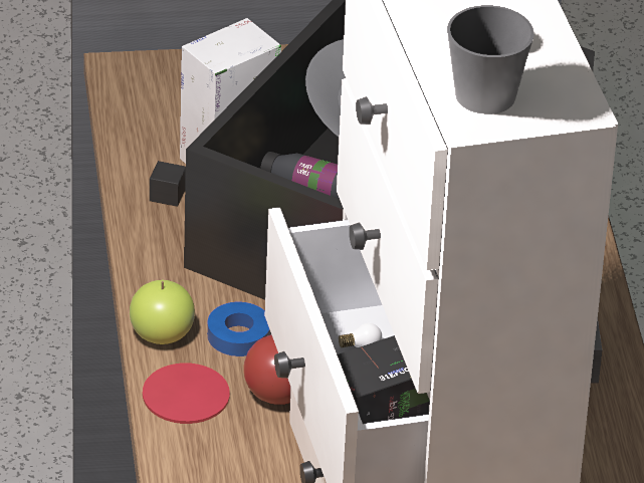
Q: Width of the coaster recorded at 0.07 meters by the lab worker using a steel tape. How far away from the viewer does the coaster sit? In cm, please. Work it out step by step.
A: True size = 7.0 cm, as given
Opposite edges: (143, 393), (229, 393)
Size in the image = 229 - 143 = 86 px
Focal length ~ 4130 px
Depth = focal length * true size / size in the image = 4130 * 7.0 / 86 = 336.2 cm
